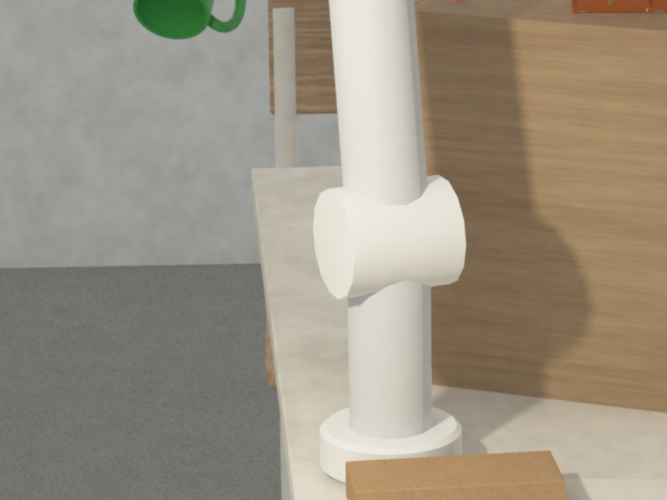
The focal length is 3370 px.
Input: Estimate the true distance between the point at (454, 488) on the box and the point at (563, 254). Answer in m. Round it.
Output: 0.3 m
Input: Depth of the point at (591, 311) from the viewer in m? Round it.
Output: 2.7 m
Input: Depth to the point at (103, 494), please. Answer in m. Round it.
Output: 5 m
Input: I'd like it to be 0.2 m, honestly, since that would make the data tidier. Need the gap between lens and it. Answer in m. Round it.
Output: 5 m
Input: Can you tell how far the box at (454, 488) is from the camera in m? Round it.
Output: 2.5 m
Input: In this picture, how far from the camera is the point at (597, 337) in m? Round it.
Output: 2.7 m
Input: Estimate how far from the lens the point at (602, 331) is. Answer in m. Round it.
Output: 2.7 m
